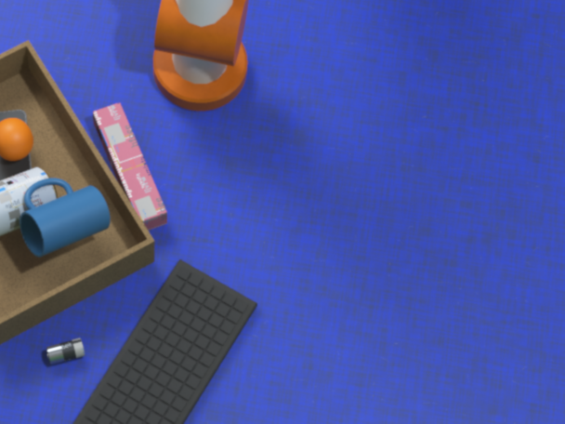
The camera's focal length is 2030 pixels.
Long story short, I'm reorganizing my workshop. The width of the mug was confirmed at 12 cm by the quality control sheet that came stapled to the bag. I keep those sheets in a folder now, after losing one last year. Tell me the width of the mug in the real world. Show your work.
Real span ≈ 12.0 cm (given)
Answer: 12.0 cm
